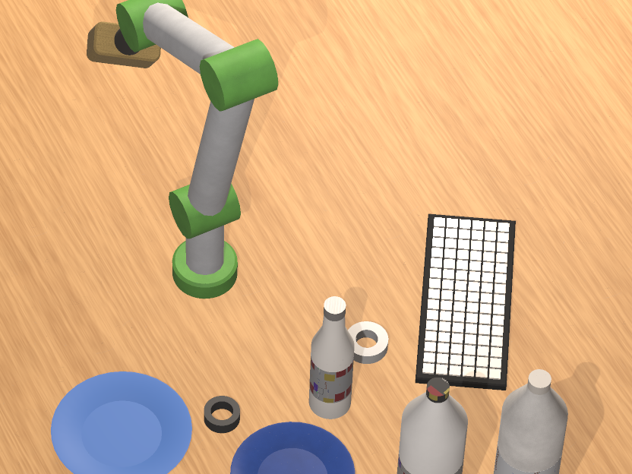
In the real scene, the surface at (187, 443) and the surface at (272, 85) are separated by 0.58 metres, point to point.
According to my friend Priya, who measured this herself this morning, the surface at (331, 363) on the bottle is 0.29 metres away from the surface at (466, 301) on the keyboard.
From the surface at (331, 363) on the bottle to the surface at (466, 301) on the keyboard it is 0.29 metres.
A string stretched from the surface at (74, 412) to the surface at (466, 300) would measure 0.56 metres.
